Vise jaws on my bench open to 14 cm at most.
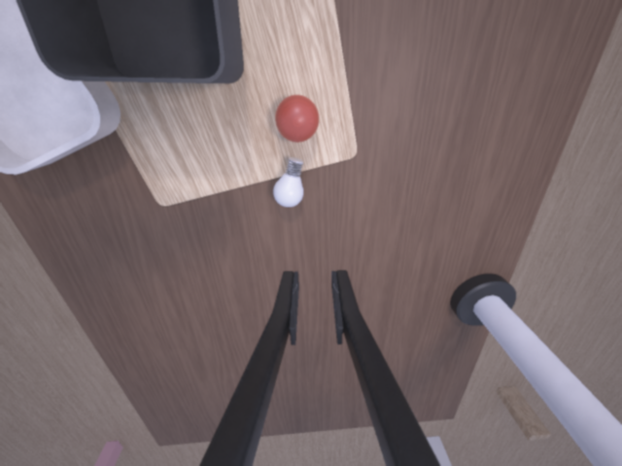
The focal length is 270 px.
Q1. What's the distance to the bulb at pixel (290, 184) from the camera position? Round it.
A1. 28 cm.

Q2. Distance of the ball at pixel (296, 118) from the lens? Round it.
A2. 24 cm.

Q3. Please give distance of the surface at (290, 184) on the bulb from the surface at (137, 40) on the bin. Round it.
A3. 18 cm.

